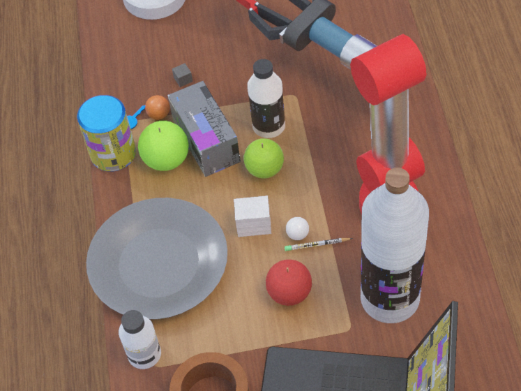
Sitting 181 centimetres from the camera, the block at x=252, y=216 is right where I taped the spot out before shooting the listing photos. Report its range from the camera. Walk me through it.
Depth ~ 181.0 cm (given)
There's nothing to calculate: the depth is 181.0 cm.
